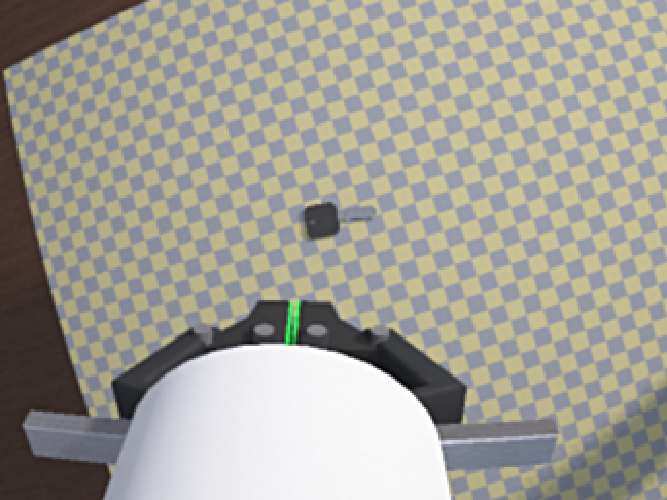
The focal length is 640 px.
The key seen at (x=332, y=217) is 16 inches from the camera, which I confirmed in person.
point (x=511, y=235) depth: 16 inches.
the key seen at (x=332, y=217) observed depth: 16 inches.
